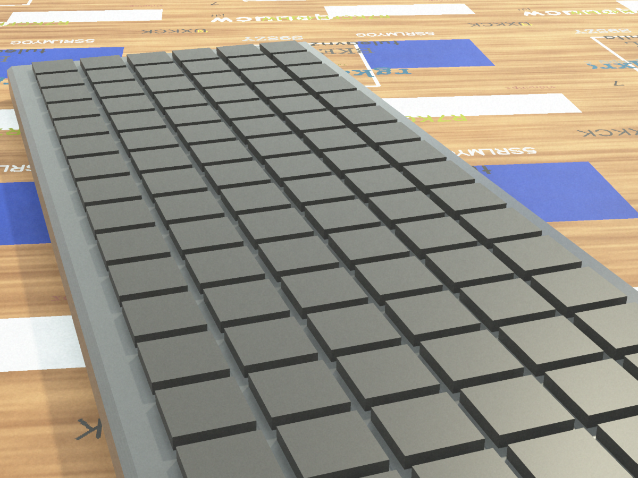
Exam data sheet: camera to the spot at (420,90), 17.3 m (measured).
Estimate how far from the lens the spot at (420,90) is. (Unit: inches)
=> 17.3 m can't be right. It looks like about 17.3 inches.
